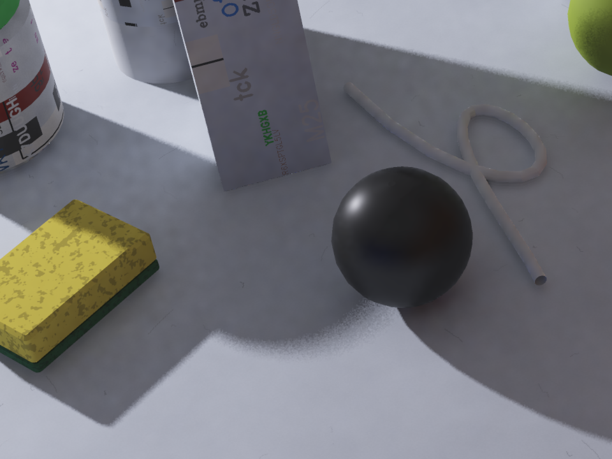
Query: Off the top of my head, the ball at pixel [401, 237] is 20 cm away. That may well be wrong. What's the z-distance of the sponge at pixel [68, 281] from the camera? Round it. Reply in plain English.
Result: The camera is separated from the sponge at pixel [68, 281] by 92 cm.
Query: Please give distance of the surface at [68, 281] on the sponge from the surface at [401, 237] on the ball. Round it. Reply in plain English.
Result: From the surface at [68, 281] on the sponge to the surface at [401, 237] on the ball it is 17 cm.
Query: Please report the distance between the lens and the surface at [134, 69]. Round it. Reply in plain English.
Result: Seen from the camera, the surface at [134, 69] lies at a depth of 108 cm.
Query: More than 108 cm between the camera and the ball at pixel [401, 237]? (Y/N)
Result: N
